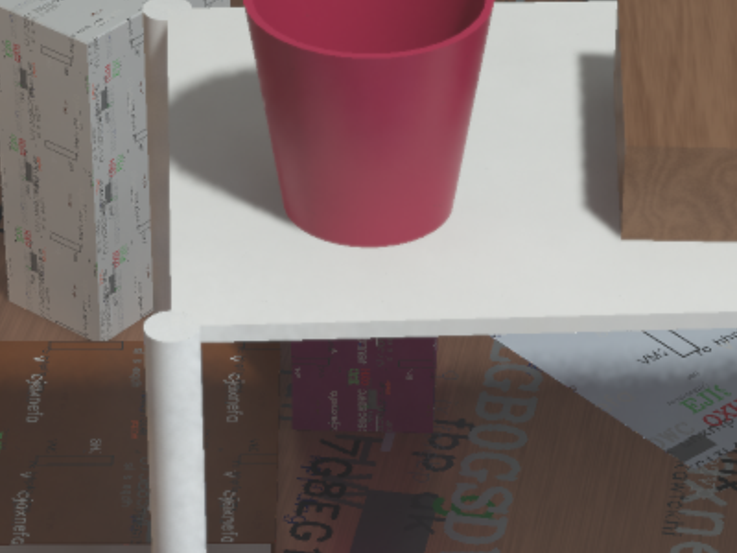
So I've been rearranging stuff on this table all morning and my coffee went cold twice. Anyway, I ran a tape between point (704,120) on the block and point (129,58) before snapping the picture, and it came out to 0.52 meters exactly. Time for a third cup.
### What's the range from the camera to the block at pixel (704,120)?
1.31 meters

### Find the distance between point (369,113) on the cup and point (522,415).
0.54 meters

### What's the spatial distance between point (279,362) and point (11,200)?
0.15 meters

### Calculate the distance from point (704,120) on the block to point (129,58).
0.52 meters

